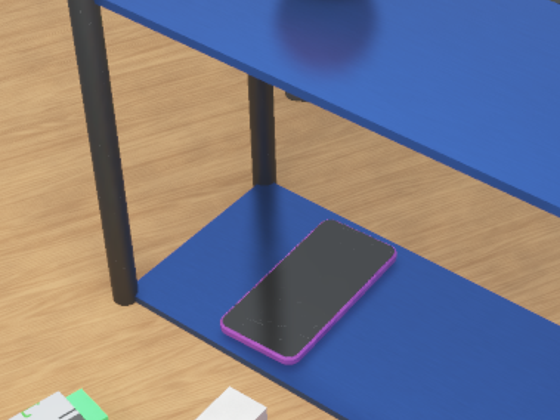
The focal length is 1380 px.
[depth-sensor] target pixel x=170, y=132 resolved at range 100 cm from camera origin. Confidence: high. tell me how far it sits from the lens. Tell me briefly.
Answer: The camera sees pixel x=170, y=132 at a depth of 100 cm.
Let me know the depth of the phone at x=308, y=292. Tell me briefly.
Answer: The phone at x=308, y=292 is at a depth of 86 cm.
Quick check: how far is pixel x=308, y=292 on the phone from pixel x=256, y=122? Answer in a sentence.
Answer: The segment joining pixel x=308, y=292 on the phone and pixel x=256, y=122 has a length of 13 cm.
